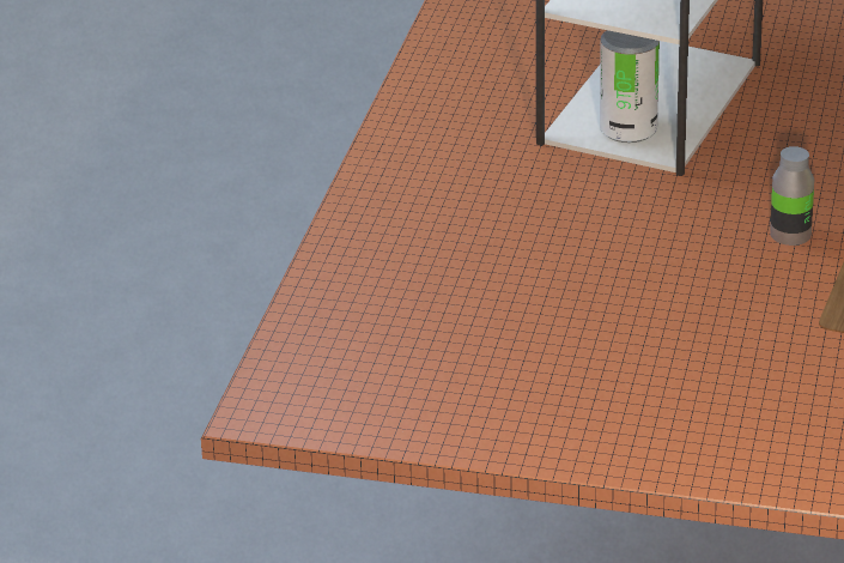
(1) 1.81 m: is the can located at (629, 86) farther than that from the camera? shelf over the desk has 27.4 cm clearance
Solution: Yep.
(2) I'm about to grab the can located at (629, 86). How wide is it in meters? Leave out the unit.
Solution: 0.06
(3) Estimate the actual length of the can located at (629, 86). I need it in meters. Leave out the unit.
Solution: 0.13
